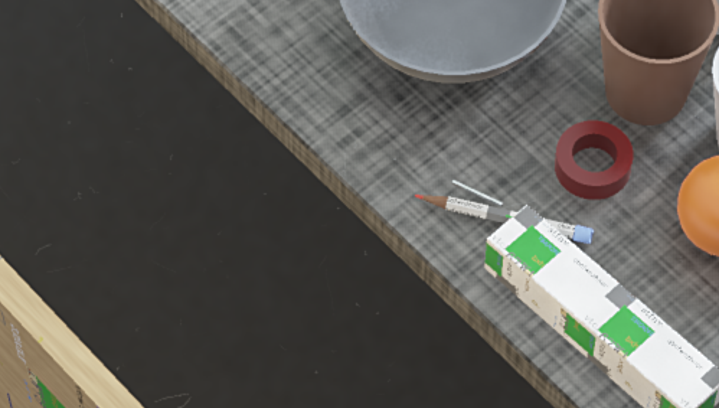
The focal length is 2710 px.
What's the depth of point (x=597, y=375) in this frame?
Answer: 1.84 m
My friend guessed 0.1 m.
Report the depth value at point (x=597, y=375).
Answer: 1.84 m
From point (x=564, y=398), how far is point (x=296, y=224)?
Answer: 0.8 m
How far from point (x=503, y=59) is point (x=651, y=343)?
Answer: 0.26 m
